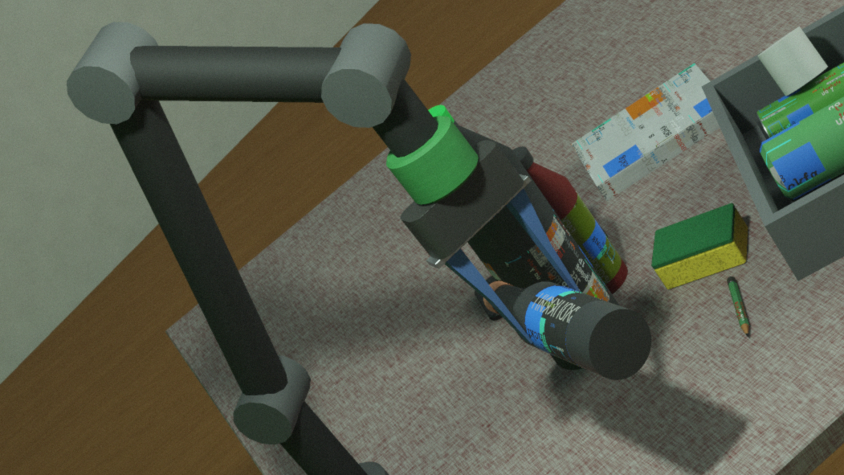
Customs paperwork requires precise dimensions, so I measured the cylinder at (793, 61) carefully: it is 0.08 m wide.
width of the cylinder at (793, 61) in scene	0.08 m.
